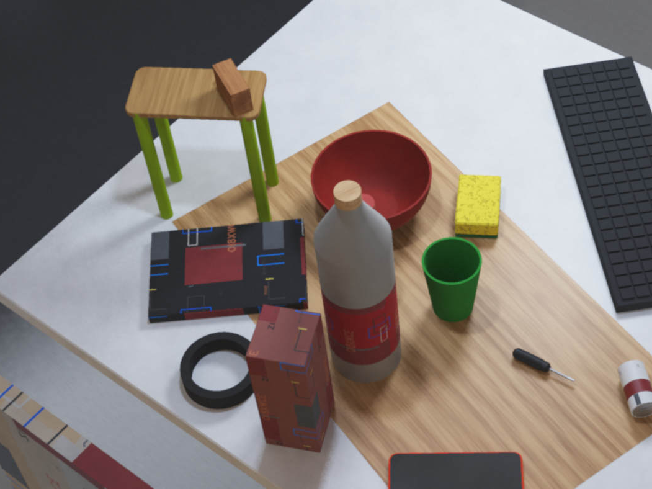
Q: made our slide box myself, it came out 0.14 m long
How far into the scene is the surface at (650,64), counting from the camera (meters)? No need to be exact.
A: 2.9 m
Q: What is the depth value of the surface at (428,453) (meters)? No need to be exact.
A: 1.6 m
